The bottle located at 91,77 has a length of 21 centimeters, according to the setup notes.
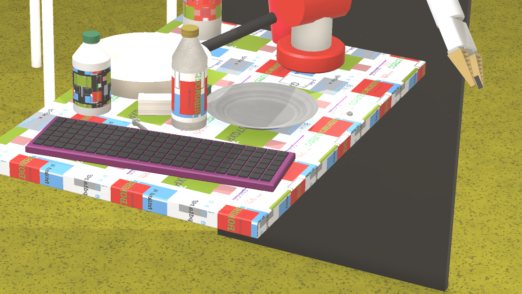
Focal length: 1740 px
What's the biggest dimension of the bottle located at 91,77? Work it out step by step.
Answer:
Actual span: about 21.0 cm (given)
There's nothing to calculate: the length is 21.0 cm.
